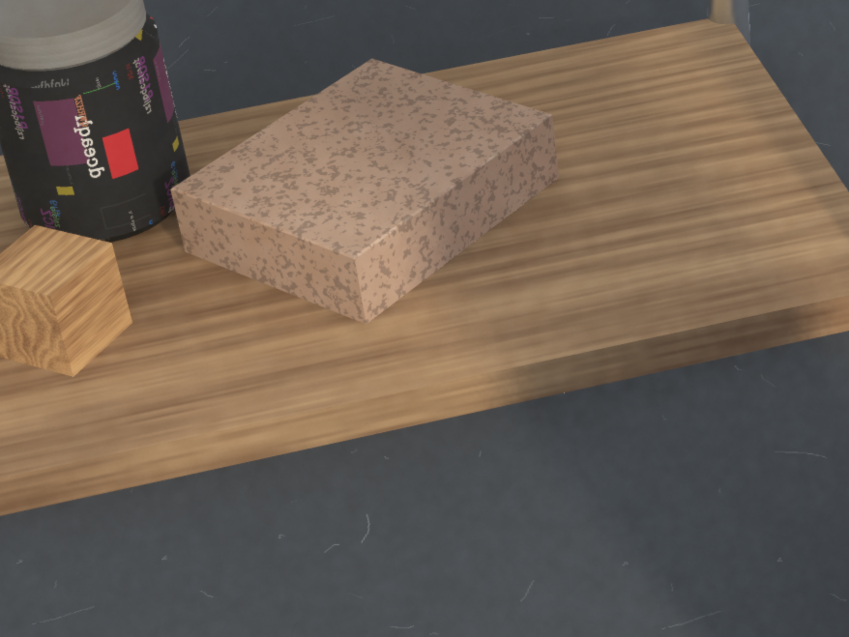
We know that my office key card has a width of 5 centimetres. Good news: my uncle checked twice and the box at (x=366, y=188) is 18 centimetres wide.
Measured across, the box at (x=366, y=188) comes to 18 centimetres.
